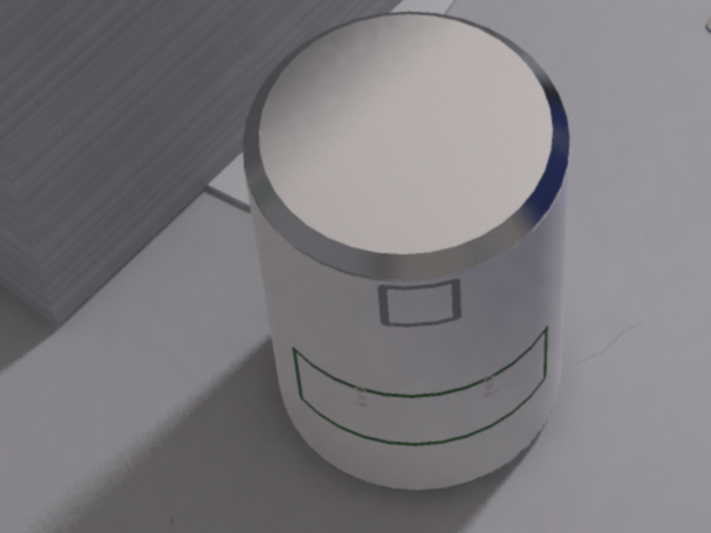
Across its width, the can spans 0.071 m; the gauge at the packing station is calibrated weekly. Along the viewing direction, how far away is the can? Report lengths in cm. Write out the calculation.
True size ≈ 7.1 cm (from the question)
Opposite edges: (258, 251), (565, 251)
Apparent size = 565 − 258 = 307 px
Focal length ≈ 2380 px
Distance from the camera = focal length × true size ÷ apparent size = 2380 × 7.1 ÷ 307 = 55.0 cm
